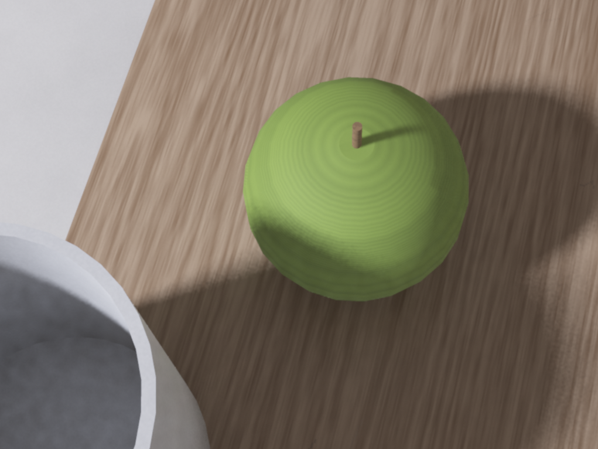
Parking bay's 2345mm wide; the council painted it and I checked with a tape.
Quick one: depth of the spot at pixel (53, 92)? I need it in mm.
337mm

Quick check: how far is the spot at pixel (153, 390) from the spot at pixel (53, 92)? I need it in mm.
162mm

